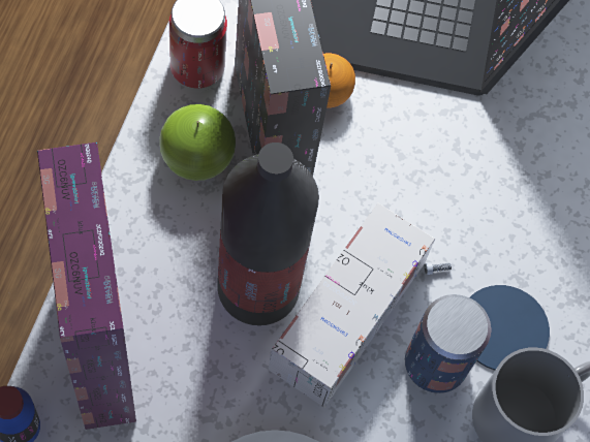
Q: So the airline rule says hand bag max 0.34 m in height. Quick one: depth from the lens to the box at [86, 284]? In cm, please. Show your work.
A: Actual size ≈ 5.1 cm
Opposite edges: (54, 290), (115, 282)
Apparent size = √((115 − 54)² + (290 − 282)²) = 62 px
Focal length ≈ 1330 px
Depth = focal length × actual size ÷ apparent size = 1330 × 5.1 ÷ 62 = 109.4 cm
